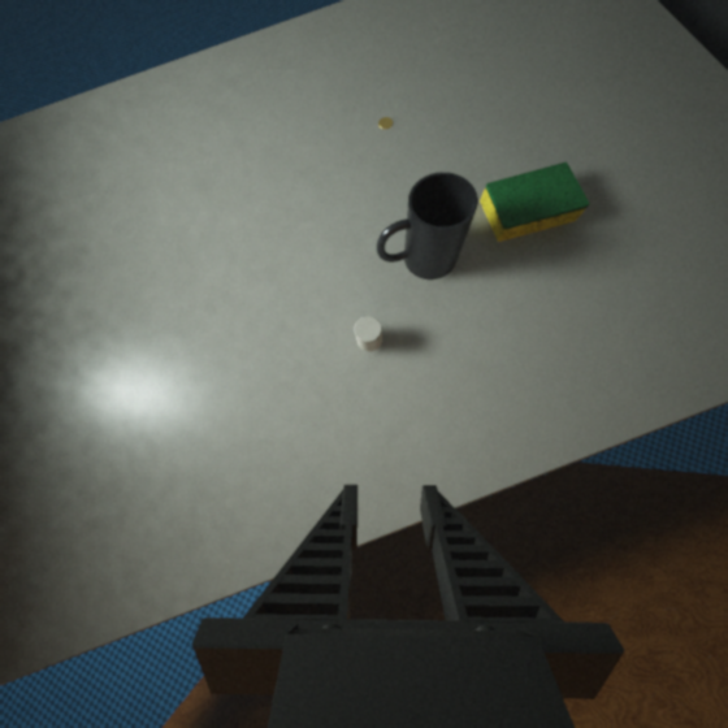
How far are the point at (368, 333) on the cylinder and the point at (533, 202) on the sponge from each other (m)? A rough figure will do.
0.26 m.
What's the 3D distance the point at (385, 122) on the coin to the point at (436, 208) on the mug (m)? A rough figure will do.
0.2 m.
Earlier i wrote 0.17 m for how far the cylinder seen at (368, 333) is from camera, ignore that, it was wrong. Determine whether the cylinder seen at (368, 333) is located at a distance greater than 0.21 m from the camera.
Yes.
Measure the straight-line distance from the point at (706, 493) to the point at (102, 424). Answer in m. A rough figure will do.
1.03 m.
